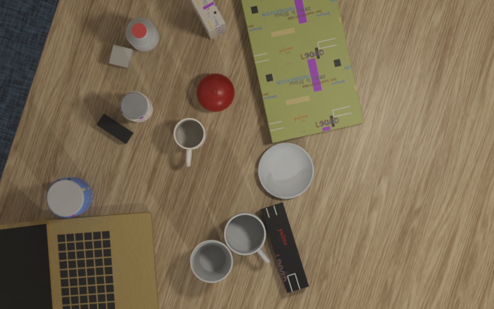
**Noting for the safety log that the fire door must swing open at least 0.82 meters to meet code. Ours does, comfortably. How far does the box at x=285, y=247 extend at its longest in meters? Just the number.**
0.19

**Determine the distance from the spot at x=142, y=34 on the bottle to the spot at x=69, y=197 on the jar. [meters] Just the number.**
0.36

